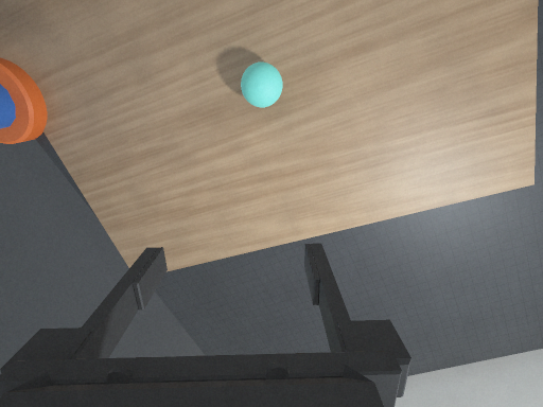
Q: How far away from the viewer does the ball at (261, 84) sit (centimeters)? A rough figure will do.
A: 25 cm
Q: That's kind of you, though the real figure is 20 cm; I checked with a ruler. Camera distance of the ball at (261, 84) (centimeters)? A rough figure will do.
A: 20 cm
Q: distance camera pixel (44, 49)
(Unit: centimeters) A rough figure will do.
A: 24 cm
